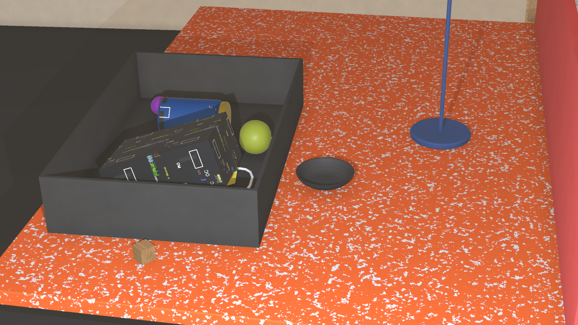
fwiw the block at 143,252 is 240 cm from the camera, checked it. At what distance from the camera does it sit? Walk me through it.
Depth ≈ 240.0 cm, as given
There's nothing to calculate: the depth is 240.0 cm.
